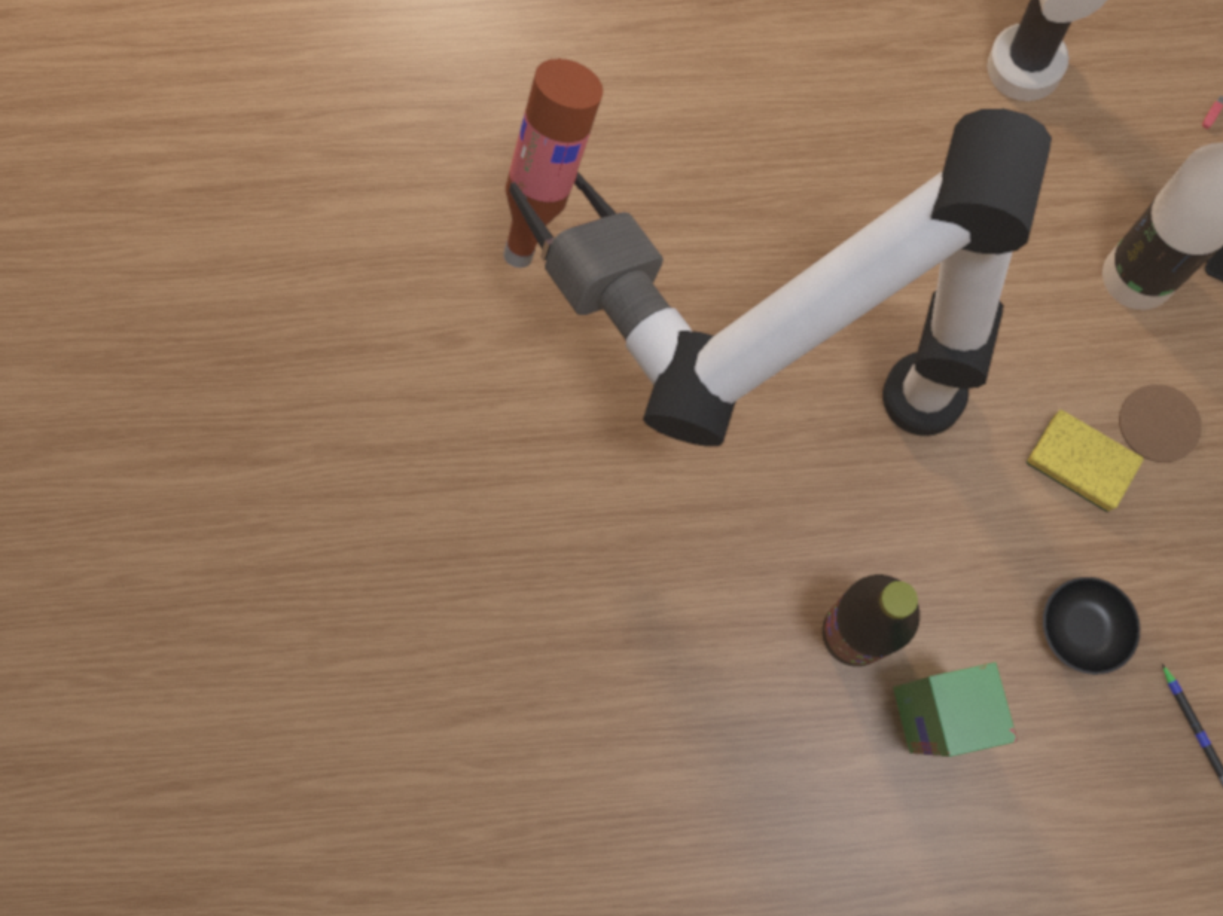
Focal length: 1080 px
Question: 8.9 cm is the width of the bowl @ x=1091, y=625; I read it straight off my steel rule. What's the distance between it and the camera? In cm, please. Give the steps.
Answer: Physical size = 8.9 cm, as given
Edge pixels: (1043, 626), (1140, 626)
Size in pixels = 1140 − 1043 = 97 px
Depth = focal length × physical size / size in pixels = 1080 × 8.9 / 97 = 99.1 cm
